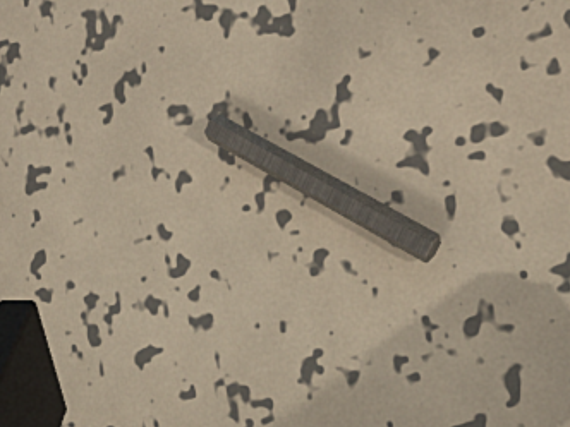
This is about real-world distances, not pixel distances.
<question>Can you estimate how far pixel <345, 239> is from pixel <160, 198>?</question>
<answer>1.8 inches</answer>
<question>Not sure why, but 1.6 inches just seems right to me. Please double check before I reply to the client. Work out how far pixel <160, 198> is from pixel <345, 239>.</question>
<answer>1.8 inches</answer>
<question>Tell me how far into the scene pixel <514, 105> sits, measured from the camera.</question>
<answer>6 inches</answer>
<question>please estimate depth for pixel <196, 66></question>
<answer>7.2 inches</answer>
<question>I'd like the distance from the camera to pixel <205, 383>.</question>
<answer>7.2 inches</answer>
